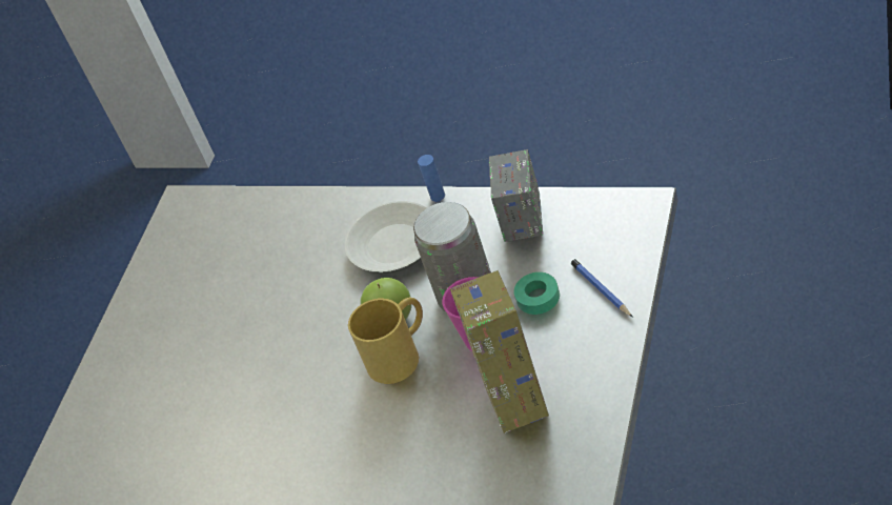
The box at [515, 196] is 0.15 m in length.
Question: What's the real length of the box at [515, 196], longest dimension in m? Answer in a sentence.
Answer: The span of the box at [515, 196] along its longest direction is 0.15 m.

